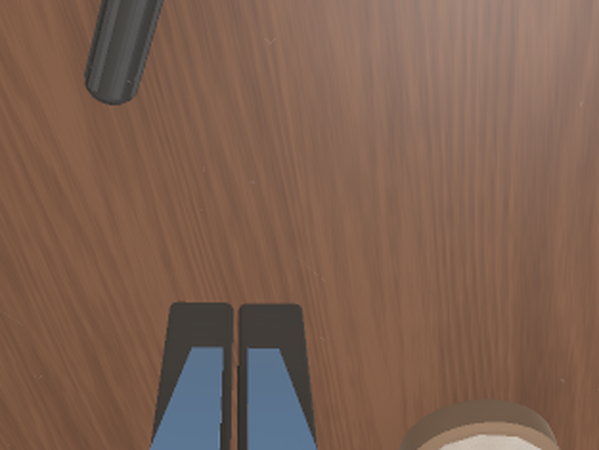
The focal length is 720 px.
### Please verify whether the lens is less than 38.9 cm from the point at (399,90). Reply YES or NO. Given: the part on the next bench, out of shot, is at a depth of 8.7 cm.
YES

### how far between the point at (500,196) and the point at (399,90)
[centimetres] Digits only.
7.2

